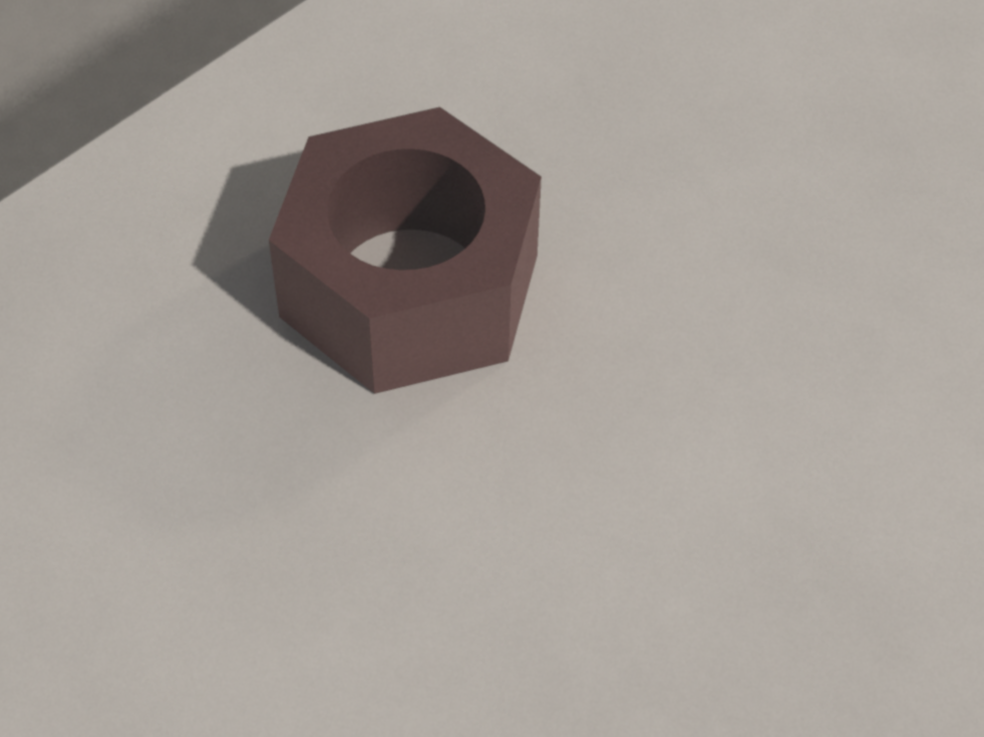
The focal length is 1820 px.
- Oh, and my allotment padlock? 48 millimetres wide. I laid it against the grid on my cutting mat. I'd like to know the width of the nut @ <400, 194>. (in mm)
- 43 mm
